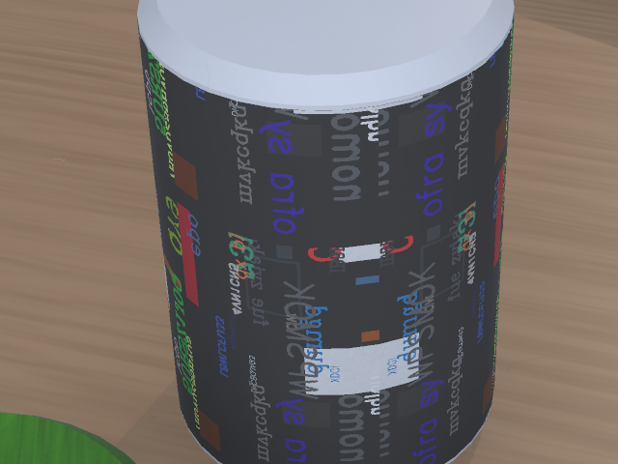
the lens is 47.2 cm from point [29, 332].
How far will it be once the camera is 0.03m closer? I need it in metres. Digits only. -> 0.442
